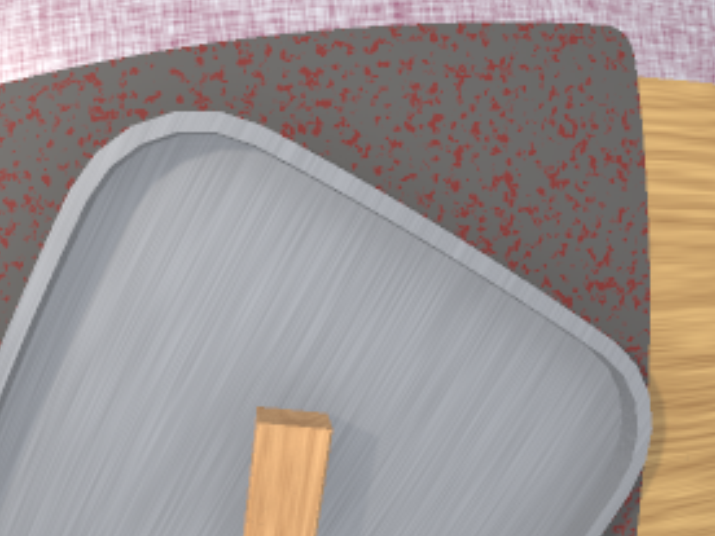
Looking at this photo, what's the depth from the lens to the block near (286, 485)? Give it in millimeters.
241mm
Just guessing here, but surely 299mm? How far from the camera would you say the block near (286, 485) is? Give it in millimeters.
241mm
